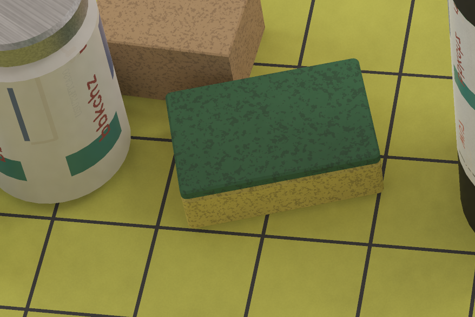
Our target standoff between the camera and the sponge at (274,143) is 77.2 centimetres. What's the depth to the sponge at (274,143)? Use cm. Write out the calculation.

Physical span: about 9.2 cm
Edge pixels: (175, 161), (372, 123)
Span in the image = sqrt((372 - 175)^2 + (161 - 123)^2) = 201 px
Focal length: about 2070 px
Depth = focal length * physical span / span in the image = 2070 * 9.2 / 201 = 94.7 cm
